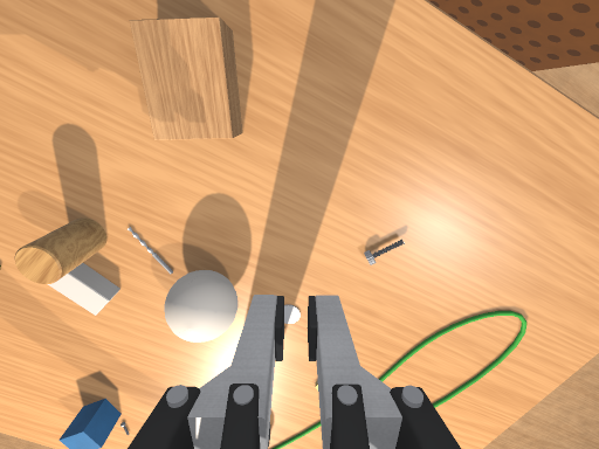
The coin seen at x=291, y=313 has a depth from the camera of 0.325 meters.
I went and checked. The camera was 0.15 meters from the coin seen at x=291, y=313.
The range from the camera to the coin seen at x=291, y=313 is 0.15 meters.
